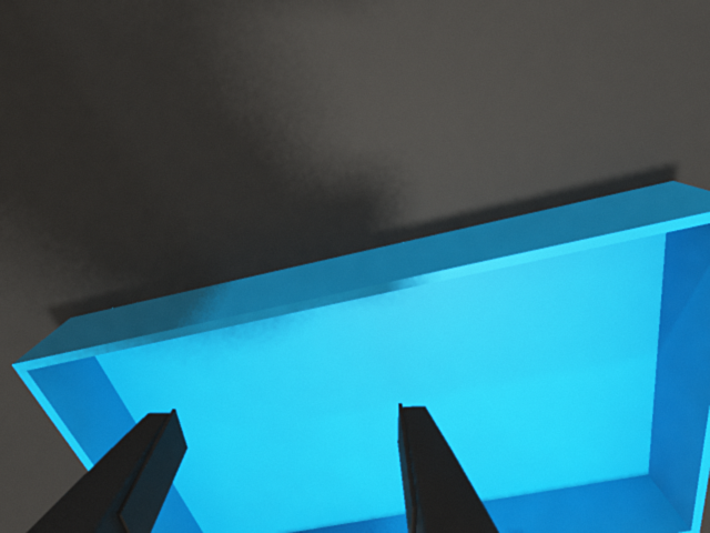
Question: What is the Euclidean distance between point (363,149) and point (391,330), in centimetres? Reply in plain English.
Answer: Between point (363,149) and point (391,330), the distance is 6.9 cm.

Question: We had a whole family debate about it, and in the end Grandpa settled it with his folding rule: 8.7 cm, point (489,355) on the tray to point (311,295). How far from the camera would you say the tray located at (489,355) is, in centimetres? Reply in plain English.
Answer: Along the camera's viewing axis, the tray located at (489,355) is 16.9 cm out.

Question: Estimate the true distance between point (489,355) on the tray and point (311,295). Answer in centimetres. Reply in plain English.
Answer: Measured in 3D, the distance from point (489,355) on the tray to point (311,295) is 8.7 cm.

